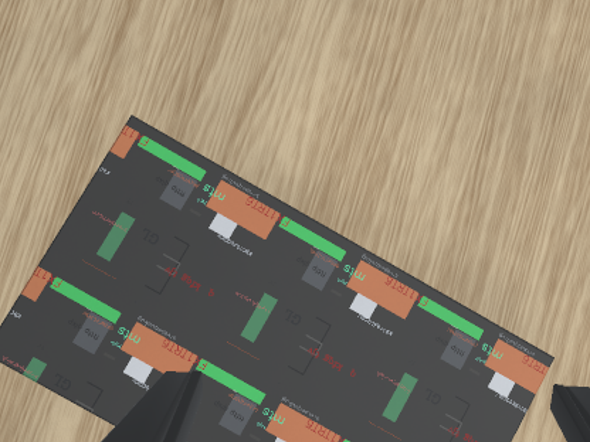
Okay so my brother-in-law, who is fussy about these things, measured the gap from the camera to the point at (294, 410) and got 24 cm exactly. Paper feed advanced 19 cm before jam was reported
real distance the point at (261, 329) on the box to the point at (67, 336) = 7 cm.
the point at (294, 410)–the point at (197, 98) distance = 16 cm.
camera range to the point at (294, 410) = 24 cm.
